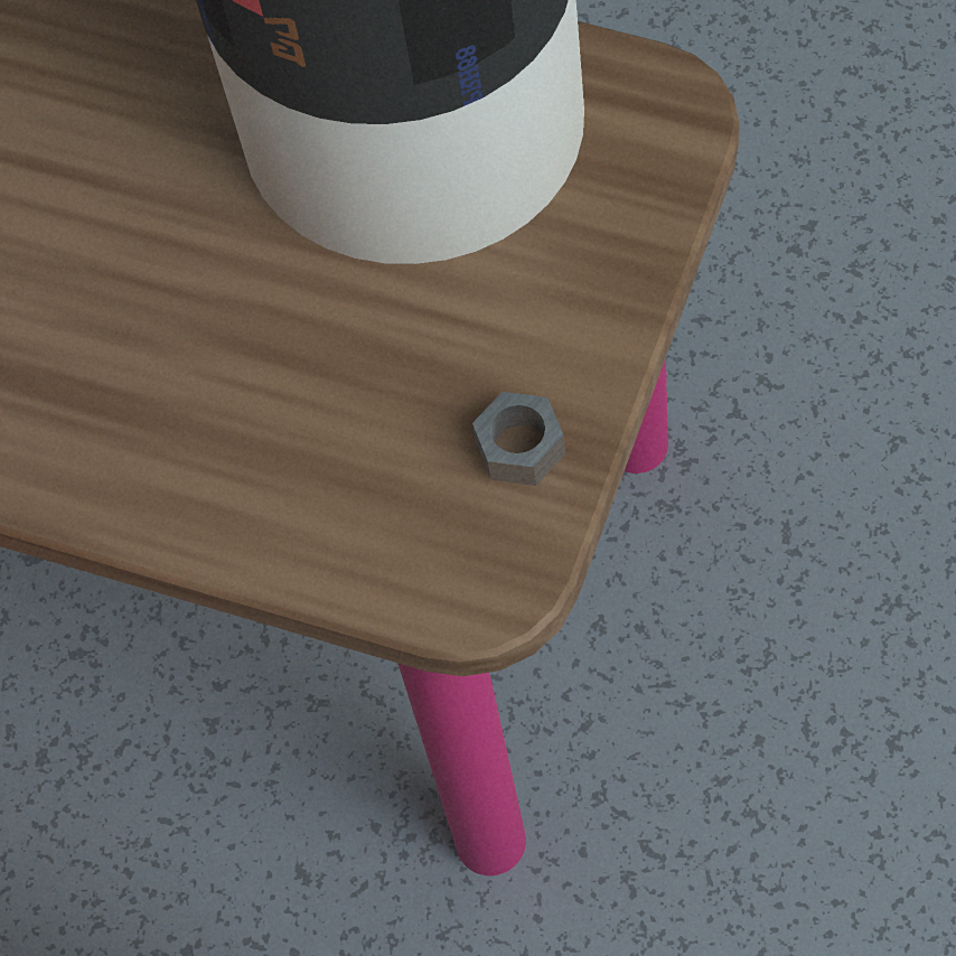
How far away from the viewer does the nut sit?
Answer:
362 mm
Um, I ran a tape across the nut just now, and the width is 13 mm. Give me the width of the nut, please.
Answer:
13 mm
